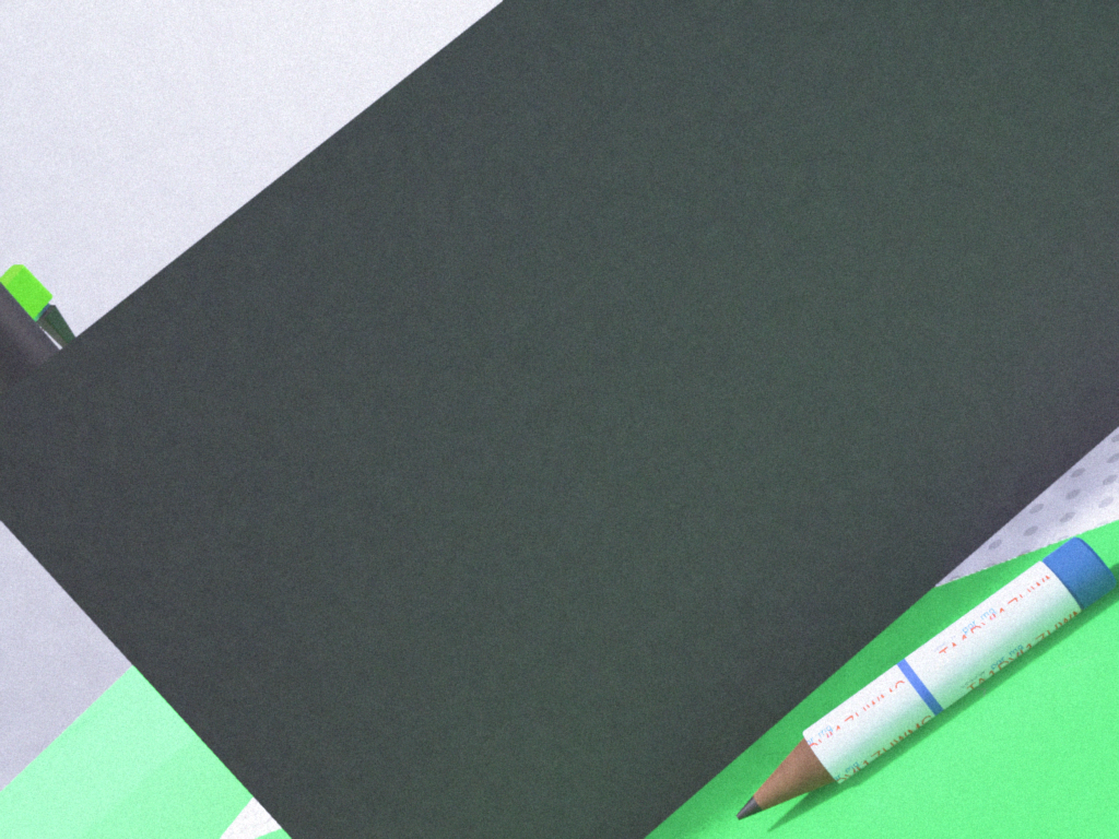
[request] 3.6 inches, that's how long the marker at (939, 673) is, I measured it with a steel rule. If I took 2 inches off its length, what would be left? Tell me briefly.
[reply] It works out to 1.6 inches.
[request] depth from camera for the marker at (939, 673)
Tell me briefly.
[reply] Seen from the camera, the marker at (939, 673) lies at a depth of 10.9 inches.
